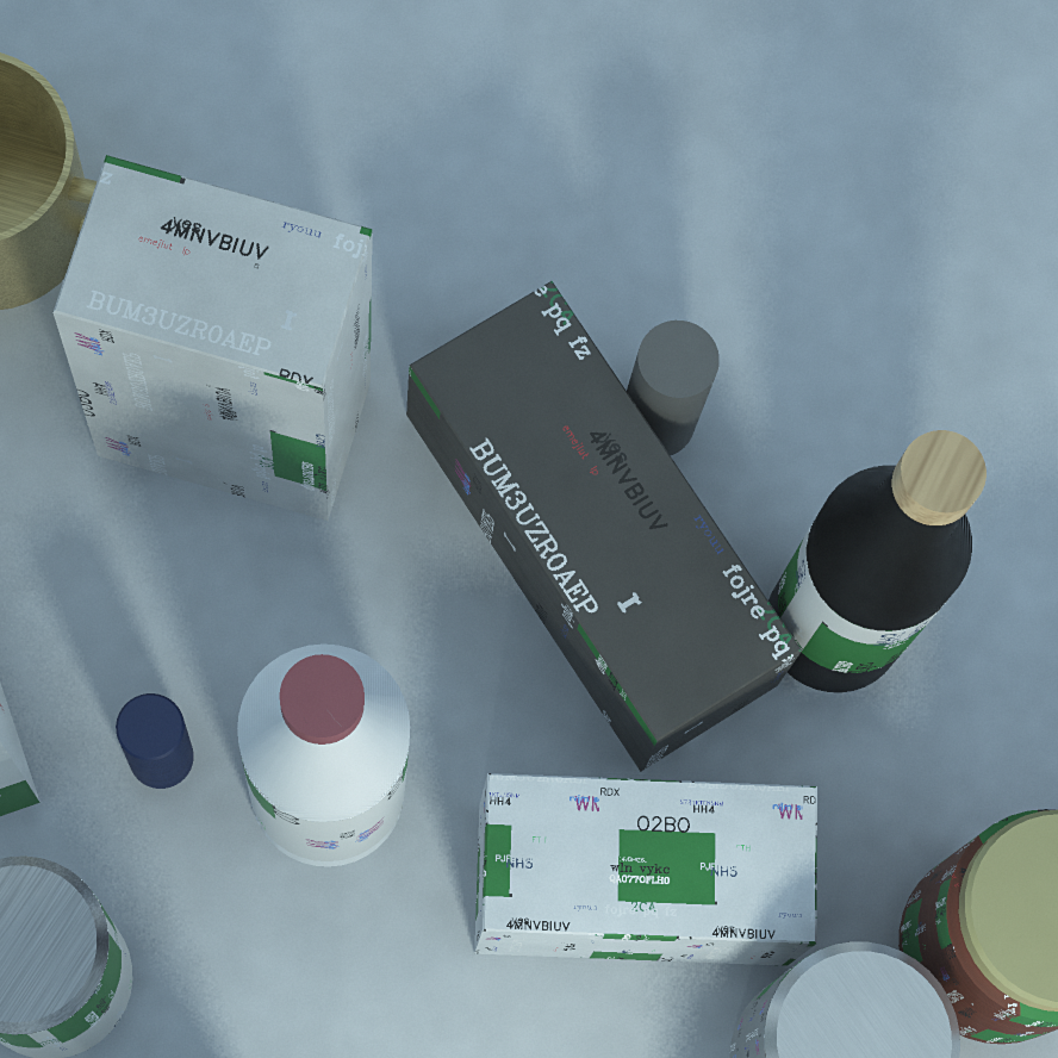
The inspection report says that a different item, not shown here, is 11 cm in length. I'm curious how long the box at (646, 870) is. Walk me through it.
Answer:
Distance from the camera ≈ 109.4 cm
Opposite edges: (478, 863), (816, 876)
Span in the image = √((816 - 478)² + (876 - 863)²) = 338 px
Focal length ≈ 2810 px
Real span = distance from the camera · span in the image / focal length = 109.4 · 338 / 2810 = 13.2 cm
